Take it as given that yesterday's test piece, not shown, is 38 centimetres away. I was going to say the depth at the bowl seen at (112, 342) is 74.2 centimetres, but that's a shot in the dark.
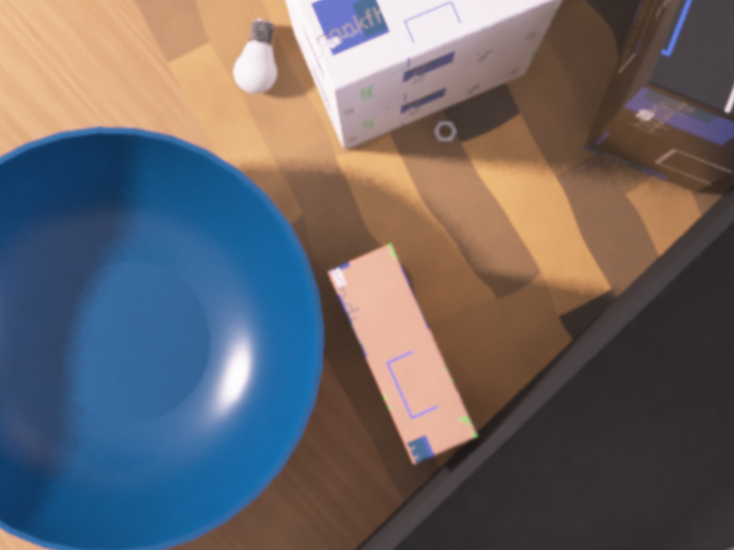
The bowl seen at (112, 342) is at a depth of 75.9 centimetres.
